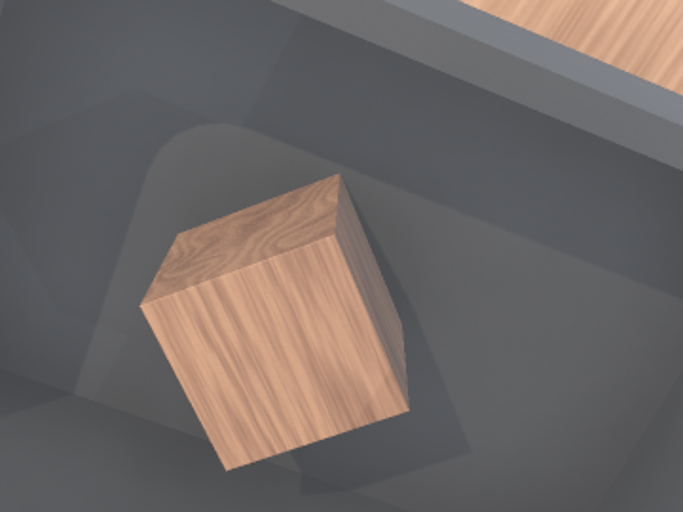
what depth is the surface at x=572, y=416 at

I'd estimate 28.3 cm.

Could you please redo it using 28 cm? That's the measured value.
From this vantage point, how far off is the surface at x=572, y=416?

No need to estimate: it's 28 cm.

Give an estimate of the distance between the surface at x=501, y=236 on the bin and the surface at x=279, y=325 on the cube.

I get 7.6 cm.

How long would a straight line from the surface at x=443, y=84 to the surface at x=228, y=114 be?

It comes to 5.7 cm.

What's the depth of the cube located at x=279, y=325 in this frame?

That's 21.6 cm.

